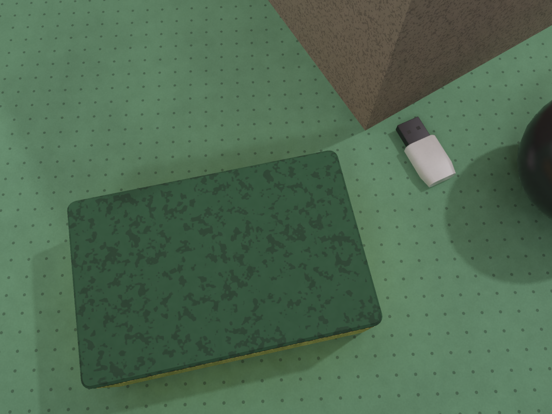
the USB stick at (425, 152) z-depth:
24 cm
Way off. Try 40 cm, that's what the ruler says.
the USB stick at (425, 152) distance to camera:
40 cm
